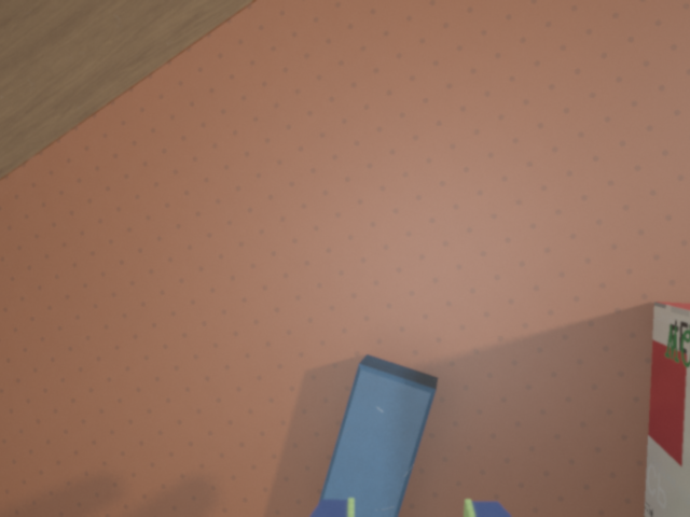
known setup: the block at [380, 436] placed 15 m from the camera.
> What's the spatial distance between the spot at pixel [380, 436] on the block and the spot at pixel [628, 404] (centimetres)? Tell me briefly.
About 7.4 cm, straight-line.
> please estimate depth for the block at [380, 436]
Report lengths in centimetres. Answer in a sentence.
That 15 m doesn't fit this picture. I'd estimate 15 cm.
